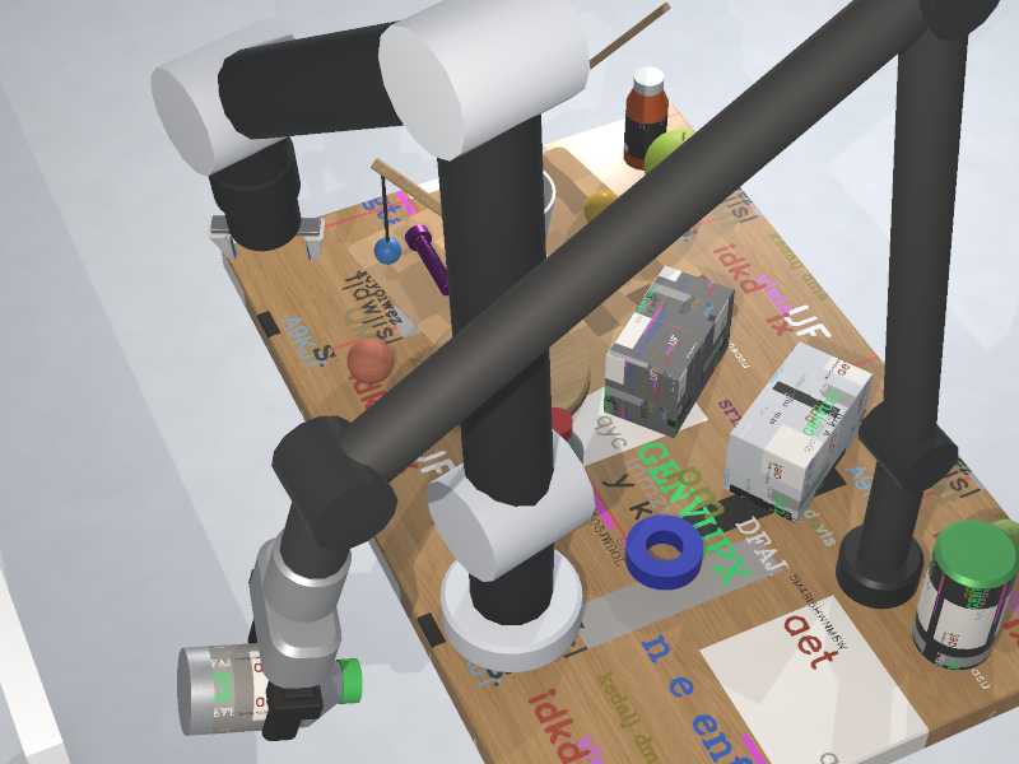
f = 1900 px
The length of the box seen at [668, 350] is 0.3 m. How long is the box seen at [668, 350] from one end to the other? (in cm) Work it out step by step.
True size = 30.0 cm (as stated)
Answer: 30.0 cm
